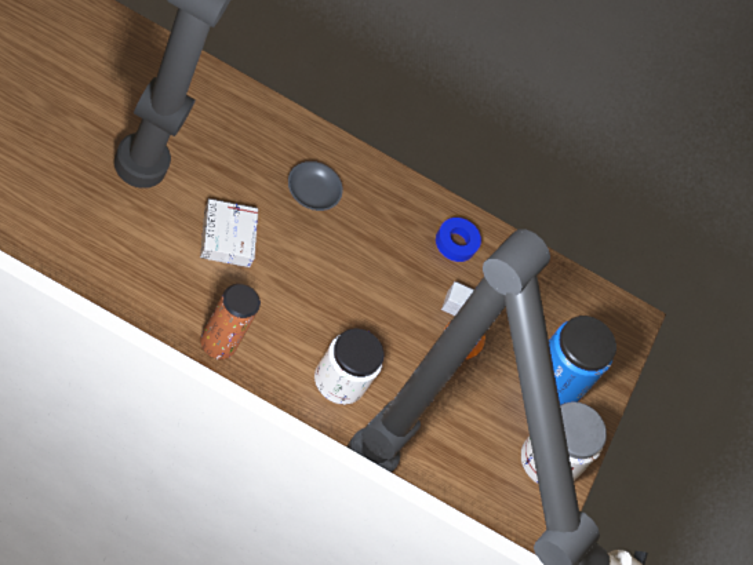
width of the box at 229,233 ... 0.08 m.
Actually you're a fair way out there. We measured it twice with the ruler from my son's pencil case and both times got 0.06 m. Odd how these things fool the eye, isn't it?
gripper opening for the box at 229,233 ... 0.06 m.
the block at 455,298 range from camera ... 2.53 m.
